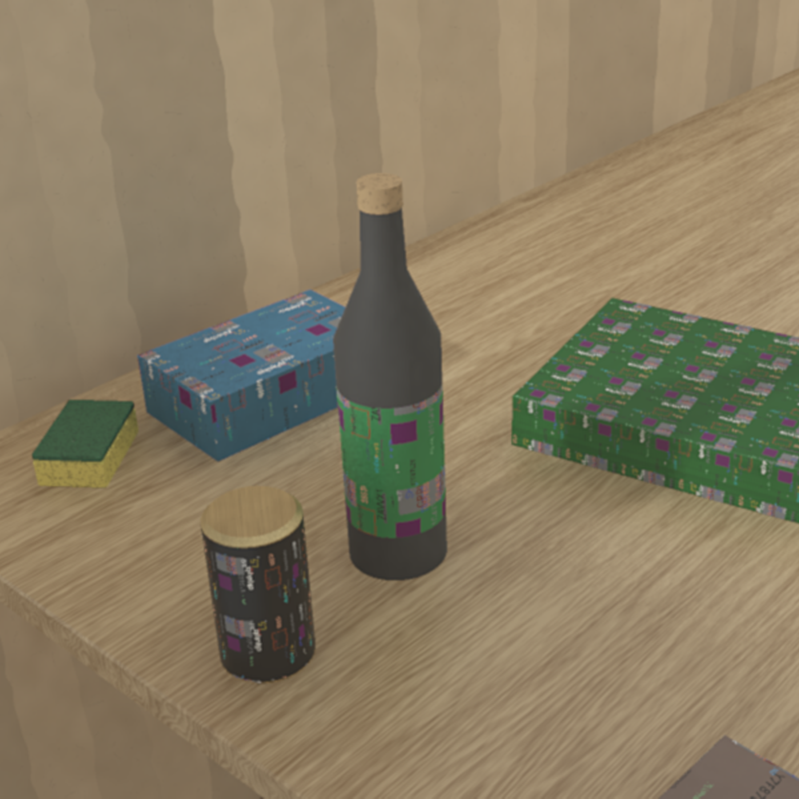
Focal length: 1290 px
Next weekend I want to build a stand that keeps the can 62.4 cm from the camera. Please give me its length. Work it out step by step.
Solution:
Distance from the camera ≈ 85.7 cm
Edge pixels: (248, 486), (268, 682)
Size in the image = √((268 - 248)² + (682 - 486)²) = 197 px
Physical size = distance from the camera · size in the image / focal length = 85.7 · 197 / 1290 = 13.1 cm
